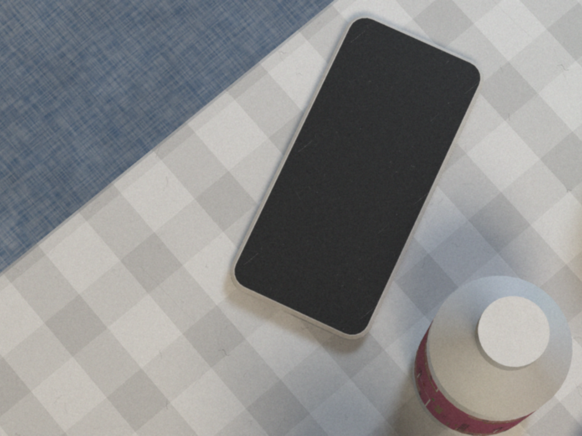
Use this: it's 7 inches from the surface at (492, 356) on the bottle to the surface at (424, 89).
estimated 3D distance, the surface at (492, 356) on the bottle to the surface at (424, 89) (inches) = 7
